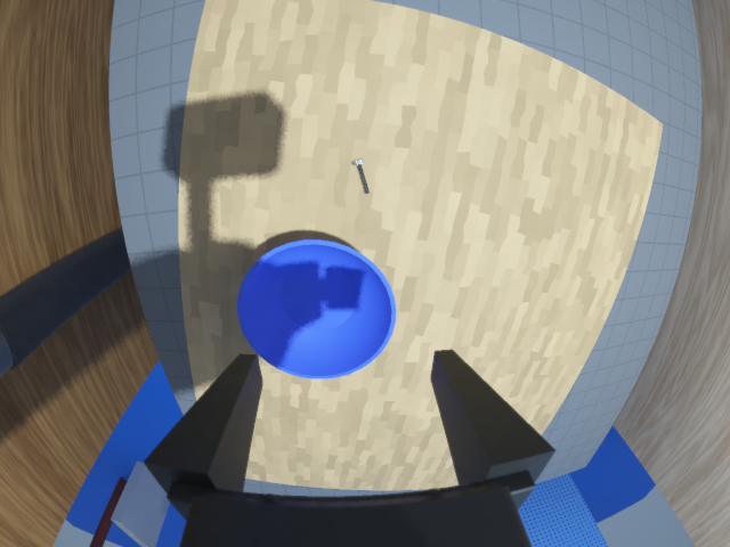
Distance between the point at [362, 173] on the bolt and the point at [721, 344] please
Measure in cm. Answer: 54.3
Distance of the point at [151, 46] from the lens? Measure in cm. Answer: 16.2
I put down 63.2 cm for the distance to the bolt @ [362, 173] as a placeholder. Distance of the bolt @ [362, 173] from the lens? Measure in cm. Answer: 20.7
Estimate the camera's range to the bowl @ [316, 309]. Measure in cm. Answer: 24.4
